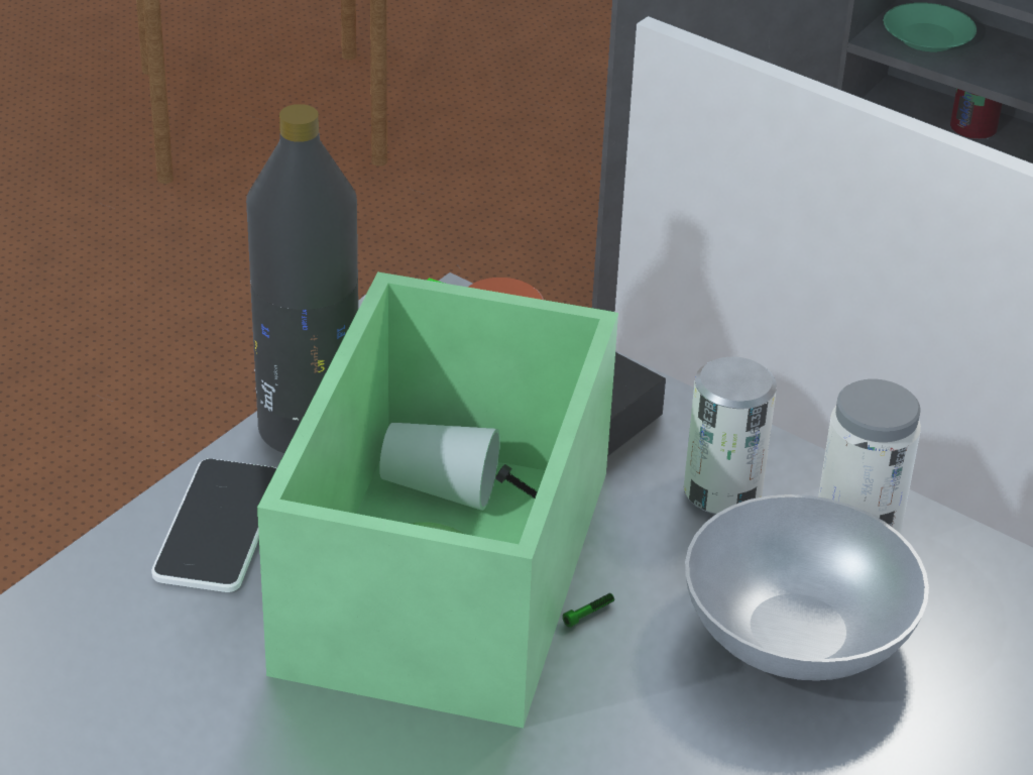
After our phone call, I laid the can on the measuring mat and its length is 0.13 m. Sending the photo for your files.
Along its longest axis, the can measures 0.13 m.
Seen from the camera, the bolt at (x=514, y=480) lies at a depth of 1.84 m.
